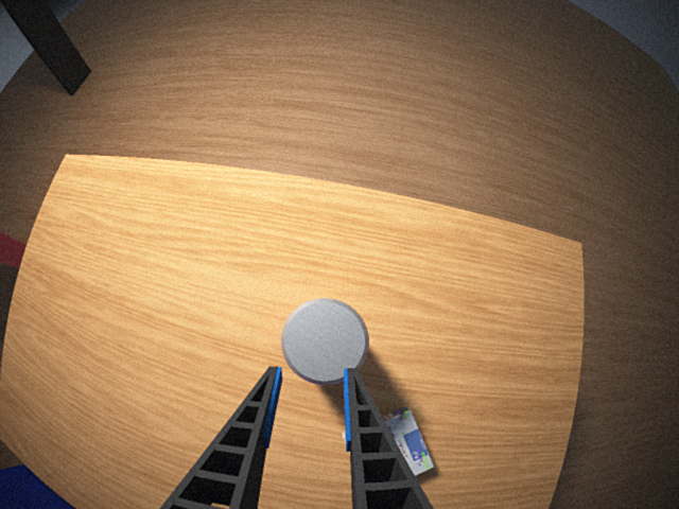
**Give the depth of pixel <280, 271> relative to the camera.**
371 mm

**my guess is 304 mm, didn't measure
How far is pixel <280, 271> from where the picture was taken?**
371 mm

